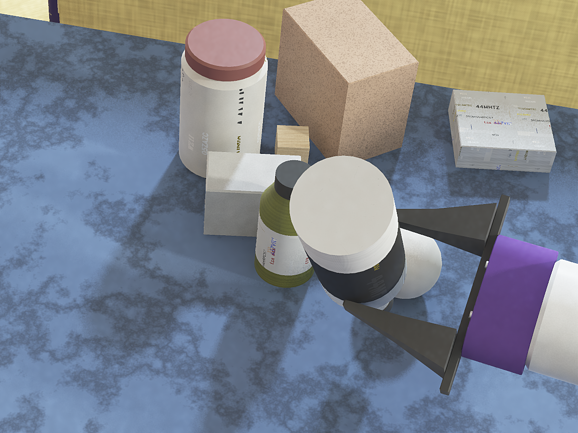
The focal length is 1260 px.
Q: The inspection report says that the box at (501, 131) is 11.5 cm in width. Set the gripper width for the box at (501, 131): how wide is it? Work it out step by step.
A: True span ≈ 11.5 cm (from the question)
There's nothing to calculate: the width is 11.5 cm.
